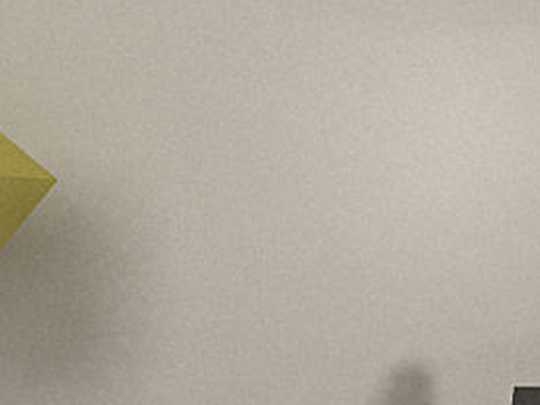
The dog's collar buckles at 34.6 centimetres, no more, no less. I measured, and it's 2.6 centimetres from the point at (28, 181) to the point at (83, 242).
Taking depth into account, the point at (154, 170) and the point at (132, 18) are 3.8 centimetres apart.
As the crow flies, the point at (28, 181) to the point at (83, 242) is 2.6 centimetres.
